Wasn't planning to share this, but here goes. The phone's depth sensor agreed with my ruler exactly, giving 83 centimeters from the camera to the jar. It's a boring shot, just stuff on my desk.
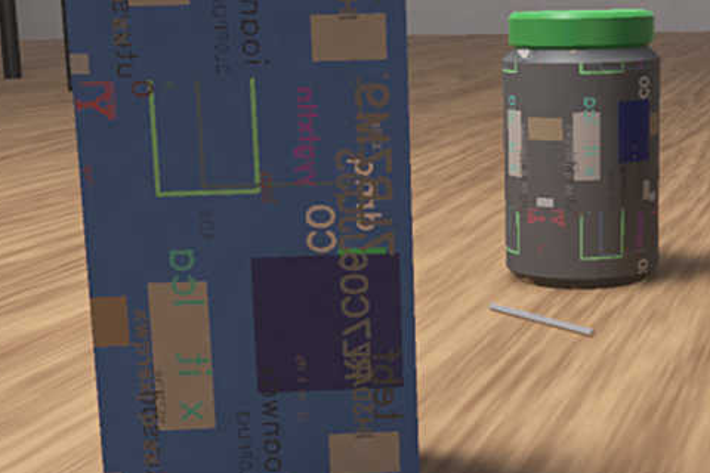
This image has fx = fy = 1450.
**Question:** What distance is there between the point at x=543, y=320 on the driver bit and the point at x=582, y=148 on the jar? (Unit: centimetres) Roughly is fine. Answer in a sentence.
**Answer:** Taking depth into account, the point at x=543, y=320 on the driver bit and the point at x=582, y=148 on the jar are 12 centimeters apart.

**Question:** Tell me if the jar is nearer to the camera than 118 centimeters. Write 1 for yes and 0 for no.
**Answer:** 1

